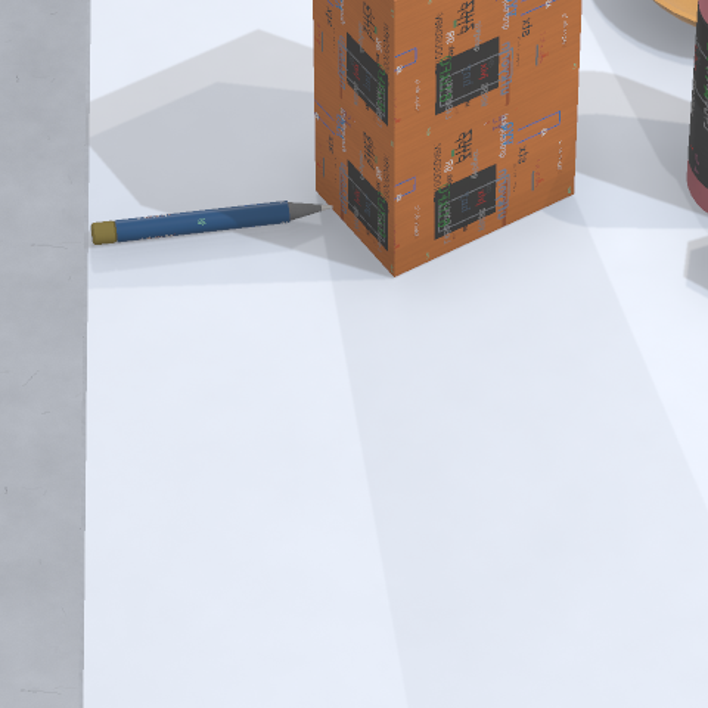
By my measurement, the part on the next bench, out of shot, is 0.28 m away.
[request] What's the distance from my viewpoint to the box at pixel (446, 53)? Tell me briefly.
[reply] Looks like 1.94 m.
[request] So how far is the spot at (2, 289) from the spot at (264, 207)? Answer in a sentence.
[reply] It's about 1 m.
